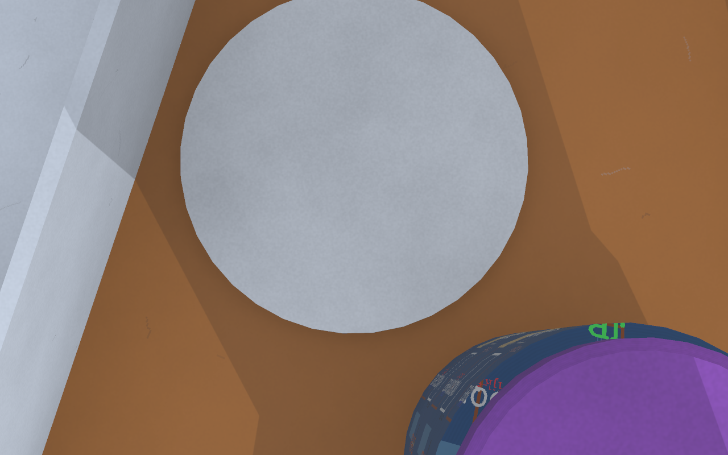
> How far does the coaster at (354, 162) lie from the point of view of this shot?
~358 mm
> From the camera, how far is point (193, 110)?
~359 mm
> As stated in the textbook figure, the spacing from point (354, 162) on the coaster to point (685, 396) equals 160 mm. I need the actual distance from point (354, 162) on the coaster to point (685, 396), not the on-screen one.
160 mm
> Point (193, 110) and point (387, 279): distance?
~66 mm
